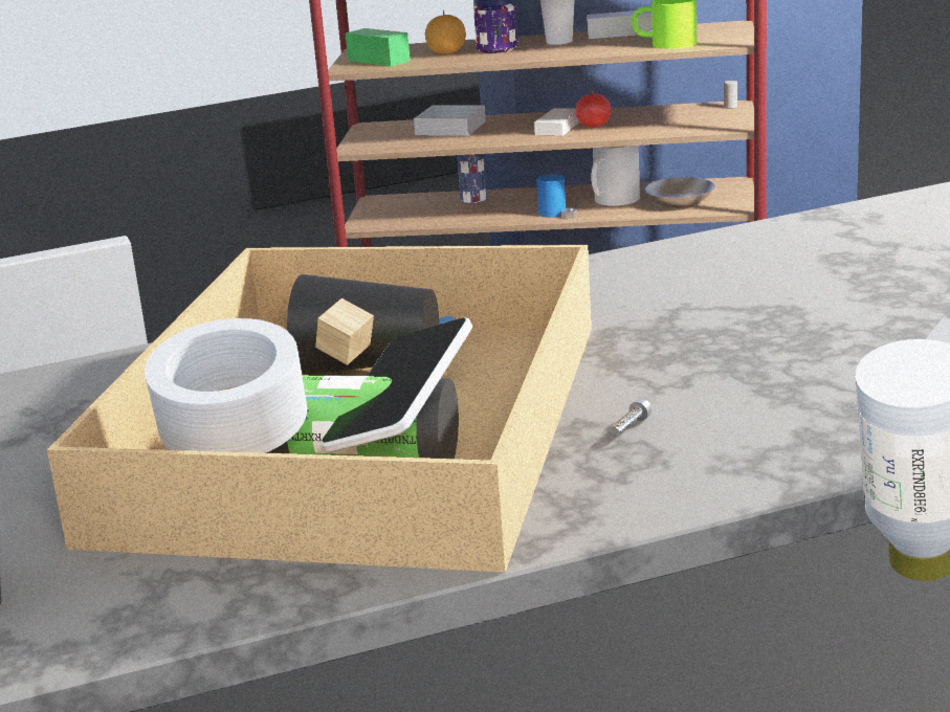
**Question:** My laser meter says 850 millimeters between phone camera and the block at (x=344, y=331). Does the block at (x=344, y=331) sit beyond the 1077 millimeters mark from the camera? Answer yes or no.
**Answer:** No

